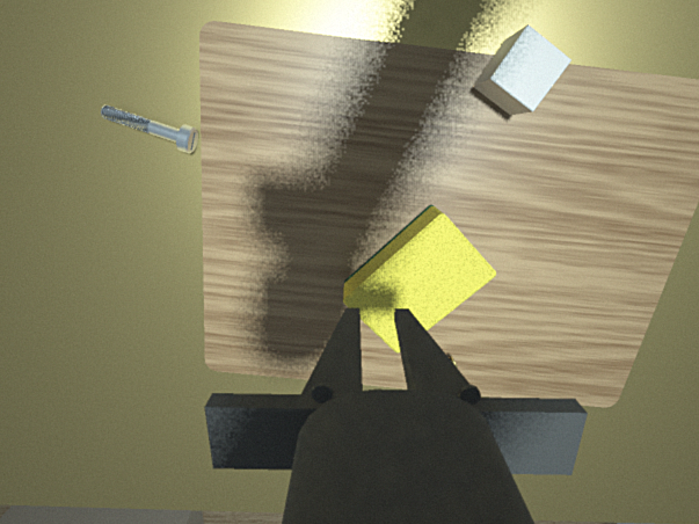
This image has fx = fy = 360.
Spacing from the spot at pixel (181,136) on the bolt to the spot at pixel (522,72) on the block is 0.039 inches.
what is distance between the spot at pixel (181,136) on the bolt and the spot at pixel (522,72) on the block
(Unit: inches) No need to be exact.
Roughly 9 inches. The 0.039 inches figure must have the wrong number or unit.
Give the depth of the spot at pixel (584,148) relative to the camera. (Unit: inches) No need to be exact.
Close to 11 inches.
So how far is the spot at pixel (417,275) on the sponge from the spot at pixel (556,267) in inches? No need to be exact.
Close to 5 inches.
